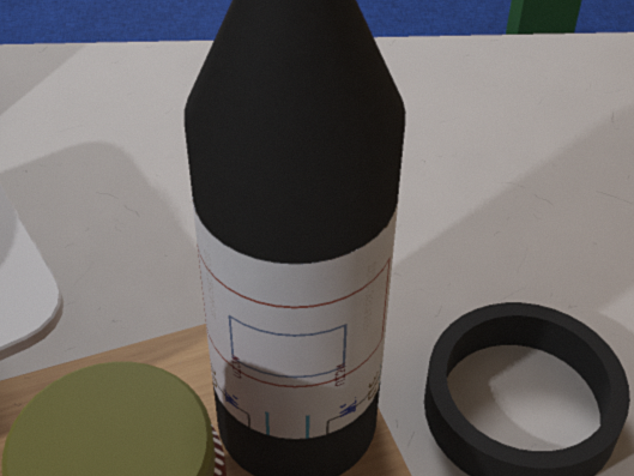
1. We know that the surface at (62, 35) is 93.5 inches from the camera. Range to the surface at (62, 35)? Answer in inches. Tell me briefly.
93.5 inches, as you mentioned.
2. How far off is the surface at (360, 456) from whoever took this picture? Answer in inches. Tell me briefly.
18.9 inches.
